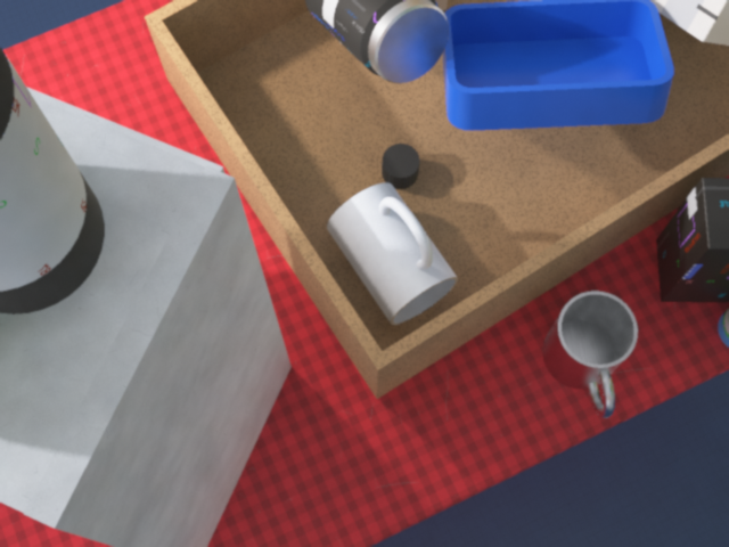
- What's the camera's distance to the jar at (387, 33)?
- About 91.6 centimetres
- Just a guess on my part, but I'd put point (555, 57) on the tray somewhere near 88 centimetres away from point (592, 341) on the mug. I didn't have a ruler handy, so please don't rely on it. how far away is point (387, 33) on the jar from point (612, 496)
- About 117.4 centimetres
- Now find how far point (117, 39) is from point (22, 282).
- About 66 centimetres
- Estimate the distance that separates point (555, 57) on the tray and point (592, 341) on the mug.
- About 27.1 centimetres
